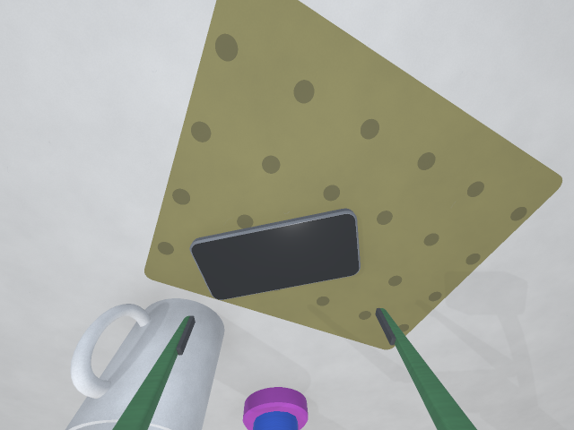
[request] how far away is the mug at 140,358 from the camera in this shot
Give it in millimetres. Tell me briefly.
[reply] Depth: 169mm.
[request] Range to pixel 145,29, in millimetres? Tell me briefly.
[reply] Somewhere near 130mm.
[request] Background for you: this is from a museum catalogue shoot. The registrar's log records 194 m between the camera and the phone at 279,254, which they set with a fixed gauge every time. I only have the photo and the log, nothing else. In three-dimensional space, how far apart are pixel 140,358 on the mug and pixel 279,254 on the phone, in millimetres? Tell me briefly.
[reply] Around 132mm.
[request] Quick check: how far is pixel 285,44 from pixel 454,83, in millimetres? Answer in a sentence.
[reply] I'd say 116mm.
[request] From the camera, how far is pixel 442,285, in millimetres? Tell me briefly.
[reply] Roughly 230mm.
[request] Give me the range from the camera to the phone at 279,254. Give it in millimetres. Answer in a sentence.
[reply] That 194 m doesn't fit this picture. I'd estimate 194mm.
